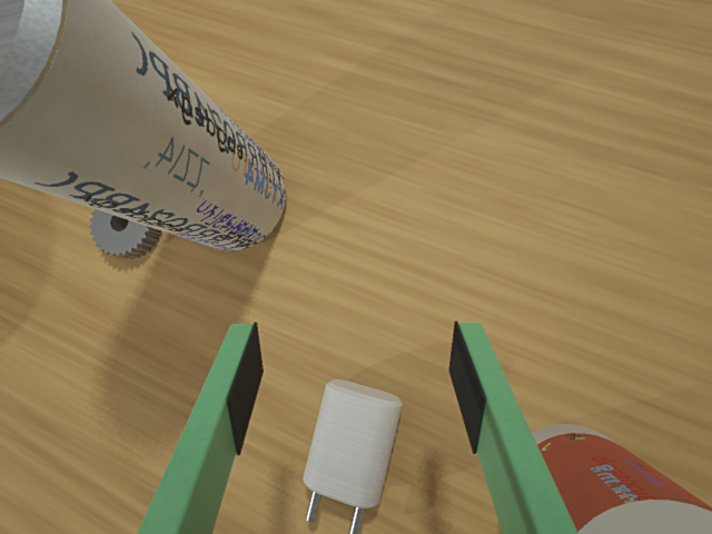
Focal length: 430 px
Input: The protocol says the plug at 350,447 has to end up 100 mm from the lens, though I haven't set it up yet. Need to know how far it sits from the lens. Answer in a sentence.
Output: Relative to the camera, the plug at 350,447 sits at a depth of 169 mm.
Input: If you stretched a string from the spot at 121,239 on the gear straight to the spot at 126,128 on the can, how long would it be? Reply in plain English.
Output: Straight-line distance, the spot at 121,239 on the gear to the spot at 126,128 on the can: 125 mm.
